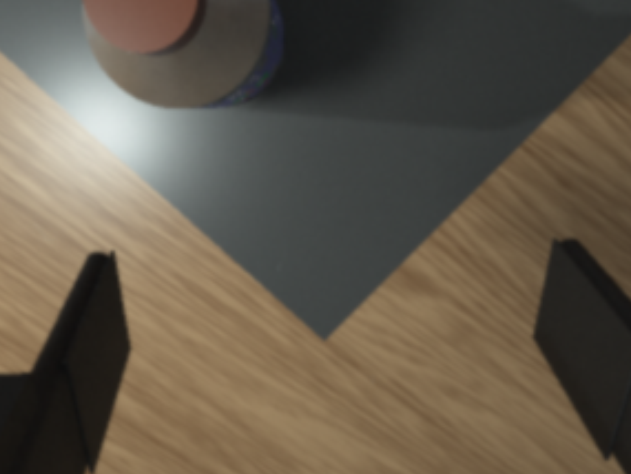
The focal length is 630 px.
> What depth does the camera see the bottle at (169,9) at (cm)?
15.8 centimeters
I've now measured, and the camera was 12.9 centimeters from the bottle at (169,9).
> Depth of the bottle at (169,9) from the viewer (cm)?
12.9 centimeters
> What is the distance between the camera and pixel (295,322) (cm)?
25.3 centimeters
